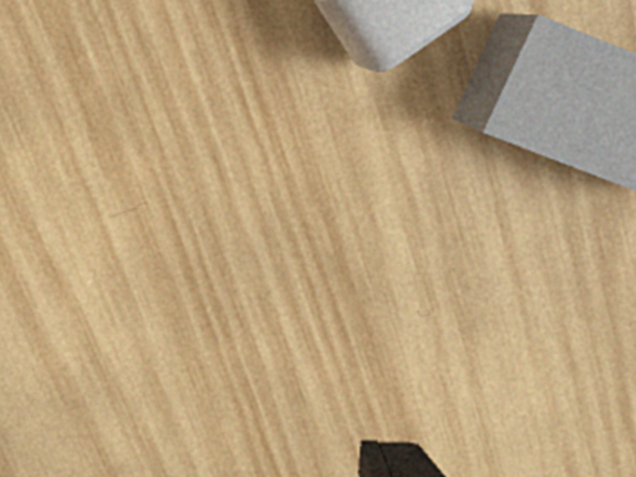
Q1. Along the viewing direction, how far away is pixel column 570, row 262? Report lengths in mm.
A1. 222

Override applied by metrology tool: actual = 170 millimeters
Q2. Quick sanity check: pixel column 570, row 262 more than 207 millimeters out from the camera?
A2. No

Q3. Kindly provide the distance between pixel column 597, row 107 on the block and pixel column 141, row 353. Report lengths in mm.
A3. 107

